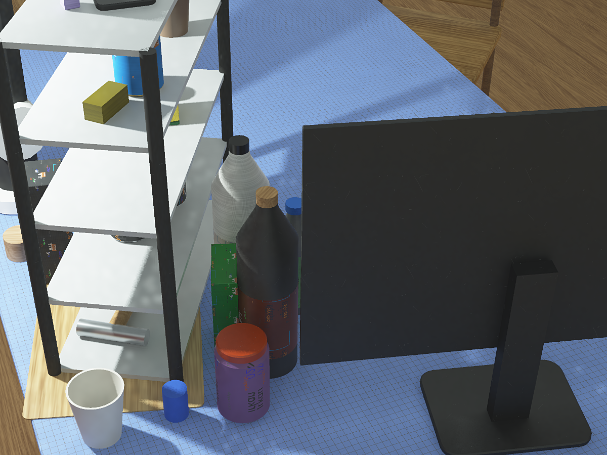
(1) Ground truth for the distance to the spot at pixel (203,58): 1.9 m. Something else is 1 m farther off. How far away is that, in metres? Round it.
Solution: 2.9 m
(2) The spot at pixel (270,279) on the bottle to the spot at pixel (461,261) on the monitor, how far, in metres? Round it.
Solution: approximately 0.2 m
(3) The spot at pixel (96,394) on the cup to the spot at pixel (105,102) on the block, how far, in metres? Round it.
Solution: approximately 0.3 m
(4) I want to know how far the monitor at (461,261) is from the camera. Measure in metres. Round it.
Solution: approximately 1.1 m
